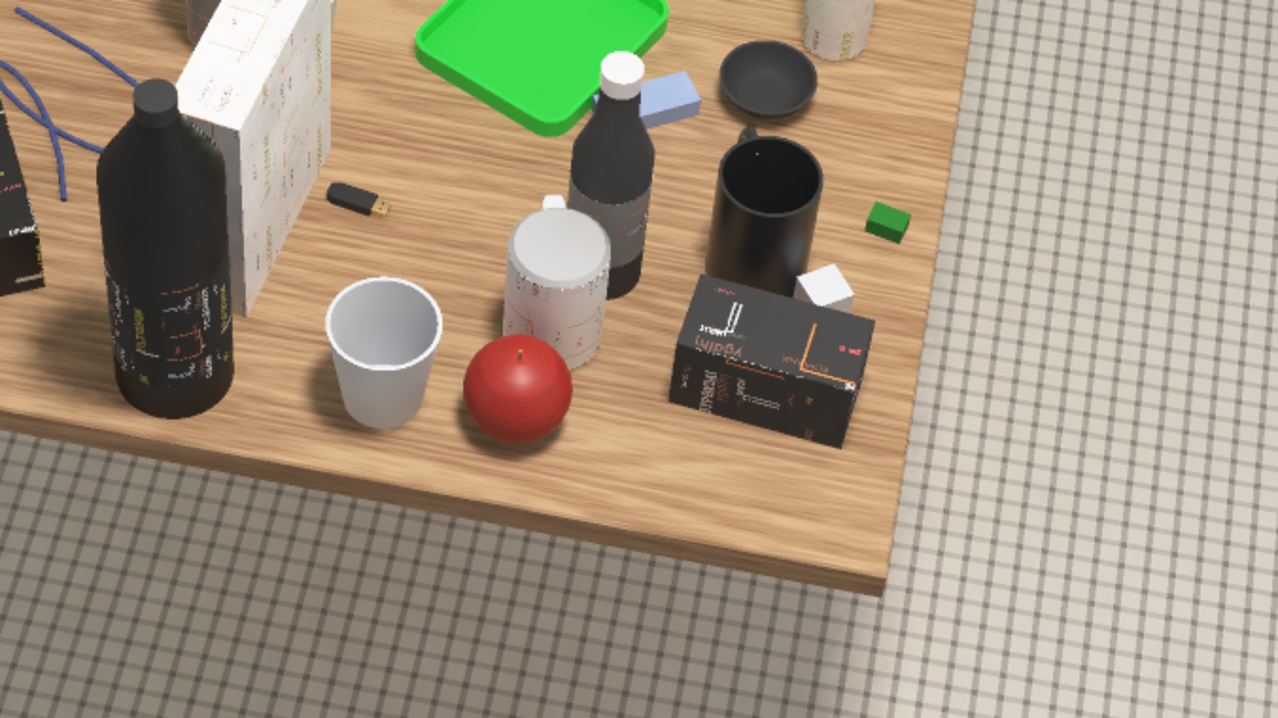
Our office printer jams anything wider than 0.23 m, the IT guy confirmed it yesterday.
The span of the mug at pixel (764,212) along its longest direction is 0.11 m.
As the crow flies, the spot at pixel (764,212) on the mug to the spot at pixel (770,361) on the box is 0.18 m.
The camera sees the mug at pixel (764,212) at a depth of 2.48 m.
